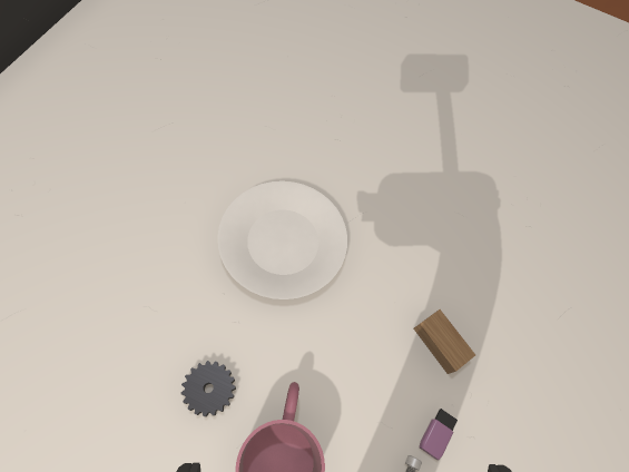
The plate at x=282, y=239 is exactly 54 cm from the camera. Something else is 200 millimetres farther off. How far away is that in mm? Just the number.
740
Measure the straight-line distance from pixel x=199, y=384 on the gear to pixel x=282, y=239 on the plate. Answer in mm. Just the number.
190
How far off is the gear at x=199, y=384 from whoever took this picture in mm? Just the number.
453
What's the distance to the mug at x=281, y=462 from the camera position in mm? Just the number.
439
